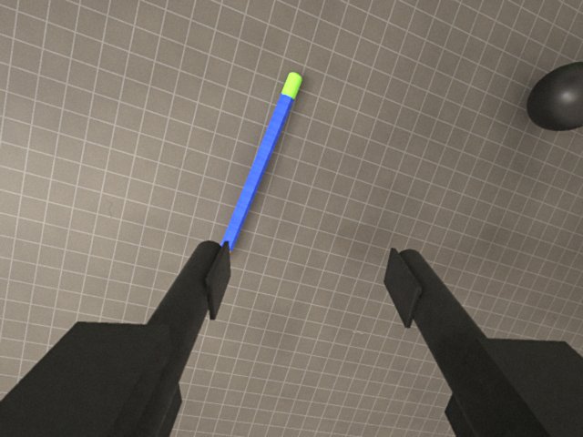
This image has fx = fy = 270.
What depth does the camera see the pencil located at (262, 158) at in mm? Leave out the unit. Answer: 176
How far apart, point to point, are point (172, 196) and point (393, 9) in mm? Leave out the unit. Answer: 189
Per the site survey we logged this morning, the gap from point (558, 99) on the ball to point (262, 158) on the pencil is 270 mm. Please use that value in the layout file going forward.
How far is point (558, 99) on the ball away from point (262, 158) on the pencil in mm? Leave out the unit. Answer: 270
